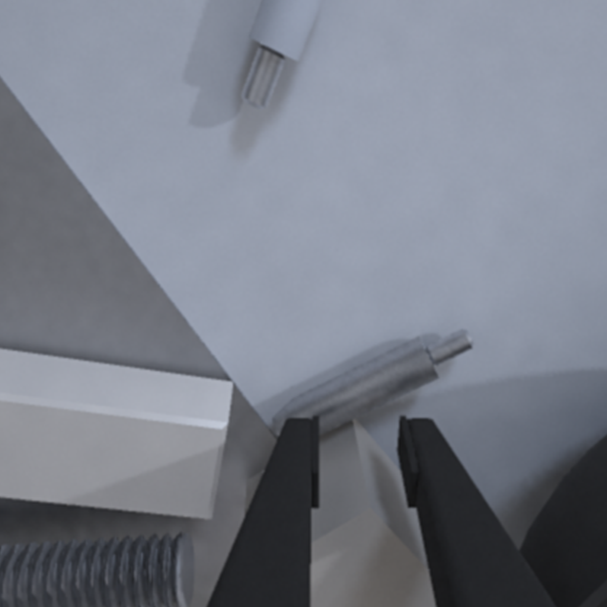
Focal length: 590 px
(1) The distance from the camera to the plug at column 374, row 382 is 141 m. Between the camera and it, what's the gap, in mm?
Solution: About 141 millimetres, going by the photo. Is 141 m a typo?
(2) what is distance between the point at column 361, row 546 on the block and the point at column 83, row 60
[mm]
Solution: 115 millimetres
